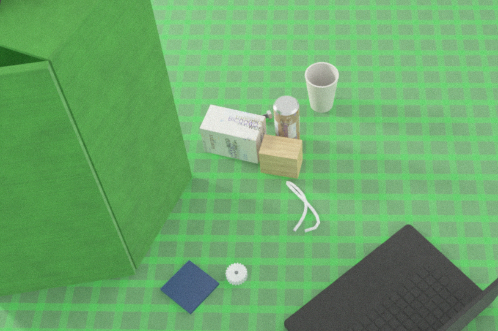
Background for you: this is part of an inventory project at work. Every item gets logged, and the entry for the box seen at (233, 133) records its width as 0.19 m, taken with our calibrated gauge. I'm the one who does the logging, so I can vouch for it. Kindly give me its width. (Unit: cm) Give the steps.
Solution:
Real size = 19.0 cm (given)
No estimate is needed, so the answer is 19.0 cm.
